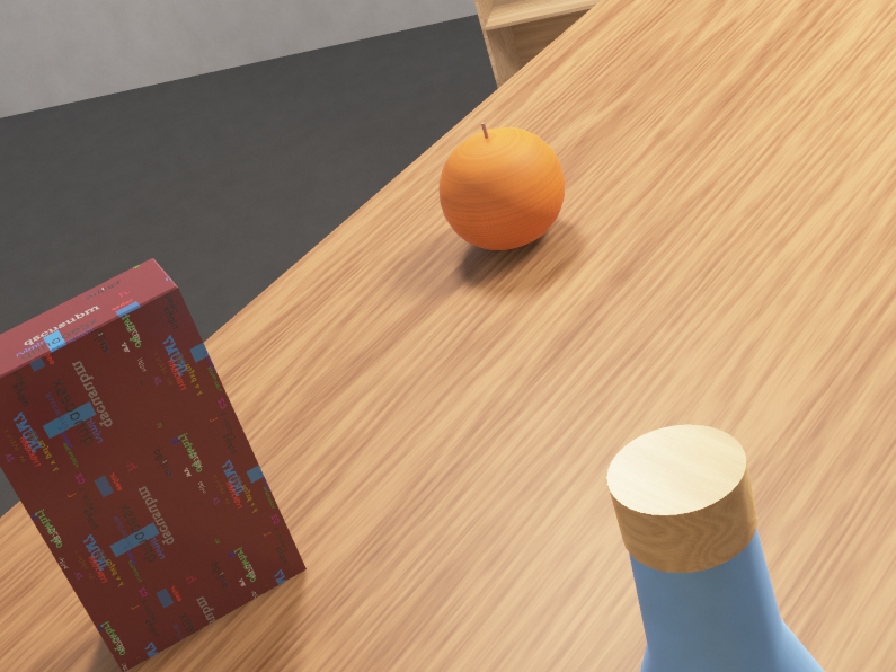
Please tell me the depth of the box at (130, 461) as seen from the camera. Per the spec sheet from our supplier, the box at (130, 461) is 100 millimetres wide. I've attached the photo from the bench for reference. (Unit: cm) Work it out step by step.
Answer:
Real span = 10.0 cm, as given
Endpoints: (32, 518), (236, 415)
Apparent span = √((236 - 32)² + (518 - 415)²) = 229 px
Focal length ≈ 1340 px
Distance = focal length · real span / apparent span = 1340 · 10.0 / 229 = 58.5 cm
